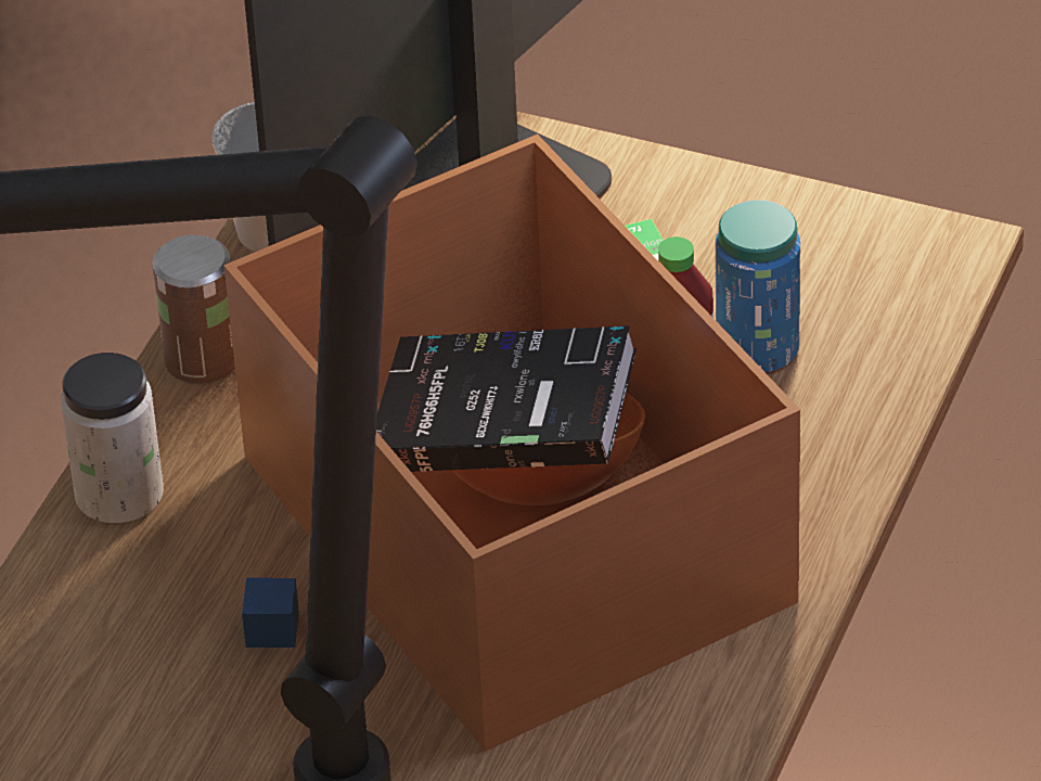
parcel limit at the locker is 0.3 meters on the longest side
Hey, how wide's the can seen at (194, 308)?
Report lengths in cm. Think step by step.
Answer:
Distance ≈ 389.5 cm
Opposite edges: (159, 311), (228, 308)
Size in pixels = sqrt((228 - 159)^2 + (311 - 308)^2) = 69 px
Focal length ≈ 4560 px
Physical size = distance * size in pixels / focal length = 389.5 * 69 / 4560 = 5.9 cm
